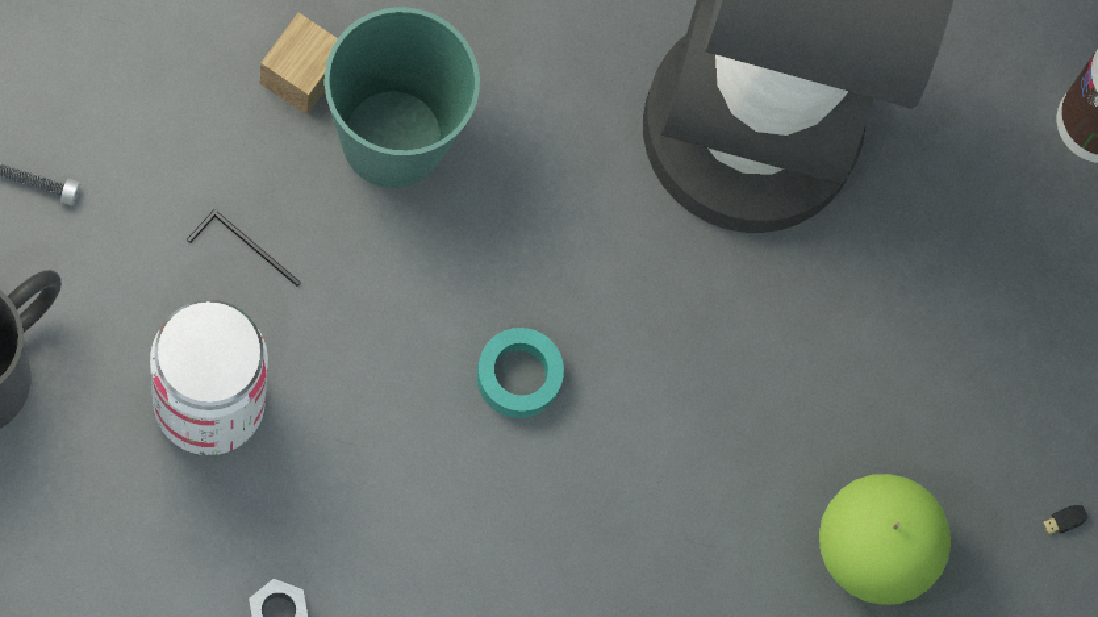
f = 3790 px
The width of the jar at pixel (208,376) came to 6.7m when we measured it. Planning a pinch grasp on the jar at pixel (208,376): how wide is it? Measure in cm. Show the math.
6.7m can't be right, so I'll go by the picture.
Depth ≈ 213.7 cm
Endpoints: (151, 377), (266, 377)
Span in the image = 266 - 151 = 115 px
Real span = depth × span in the image / focal length = 213.7 × 115 / 3790 = 6.5 cm
